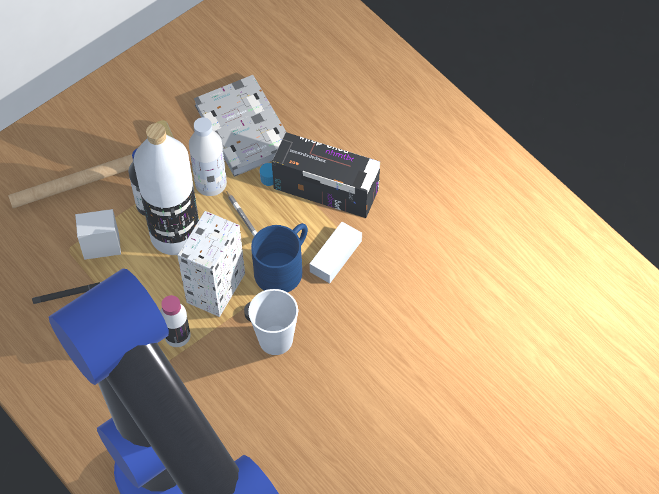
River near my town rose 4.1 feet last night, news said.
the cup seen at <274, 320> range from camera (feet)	8.1
